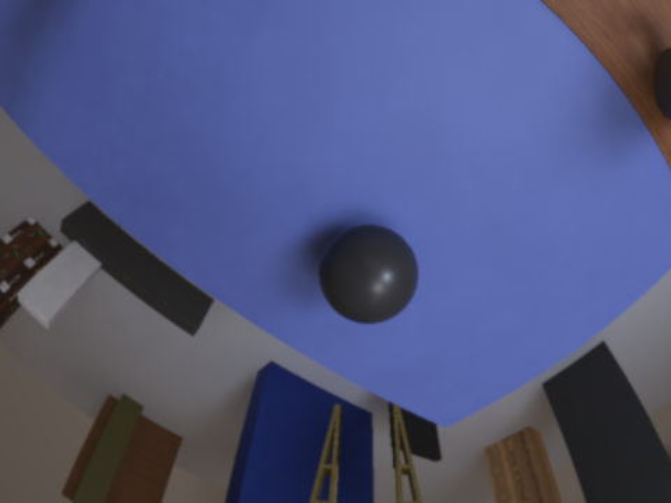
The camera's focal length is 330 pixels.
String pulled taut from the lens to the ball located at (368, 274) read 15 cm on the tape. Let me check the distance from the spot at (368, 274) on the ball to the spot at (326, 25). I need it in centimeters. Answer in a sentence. I get 12.6 cm.
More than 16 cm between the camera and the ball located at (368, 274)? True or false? false
